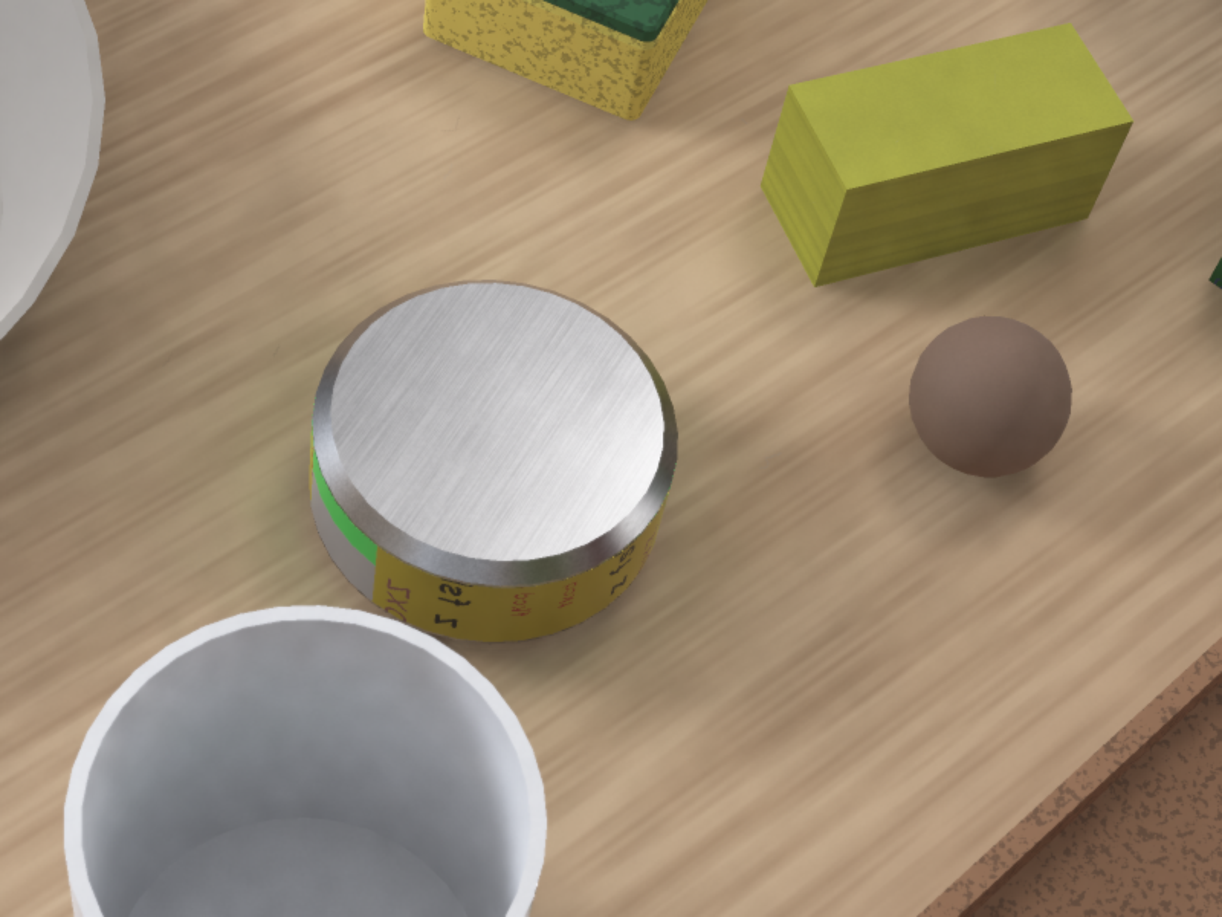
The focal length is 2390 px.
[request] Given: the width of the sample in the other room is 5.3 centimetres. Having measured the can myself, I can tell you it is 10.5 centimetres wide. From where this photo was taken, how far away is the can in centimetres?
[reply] That's 68.9 centimetres.
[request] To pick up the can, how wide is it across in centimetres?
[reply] 10.5 centimetres wide.
